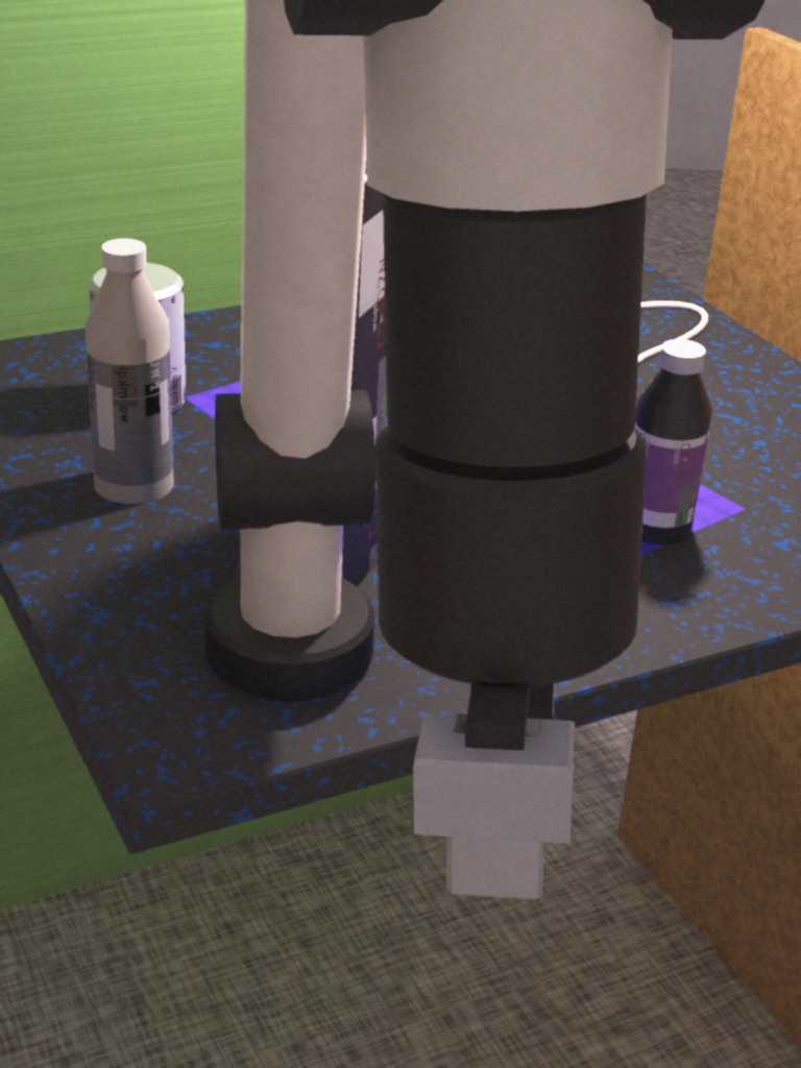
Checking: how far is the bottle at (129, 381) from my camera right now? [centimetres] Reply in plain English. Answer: 113 cm, roughly.
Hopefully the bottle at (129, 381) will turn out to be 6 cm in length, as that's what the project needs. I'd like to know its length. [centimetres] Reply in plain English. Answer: 19 cm or so.
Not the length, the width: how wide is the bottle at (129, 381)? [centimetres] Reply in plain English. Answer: Somewhere near 6 cm.
